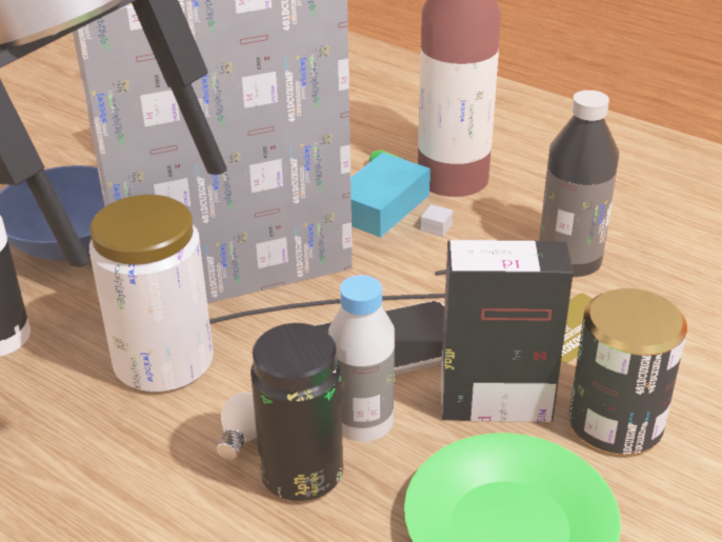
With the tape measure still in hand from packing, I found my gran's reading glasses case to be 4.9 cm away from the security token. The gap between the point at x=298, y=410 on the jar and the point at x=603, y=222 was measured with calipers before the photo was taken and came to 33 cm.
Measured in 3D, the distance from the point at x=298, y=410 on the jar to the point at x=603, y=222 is 33 cm.
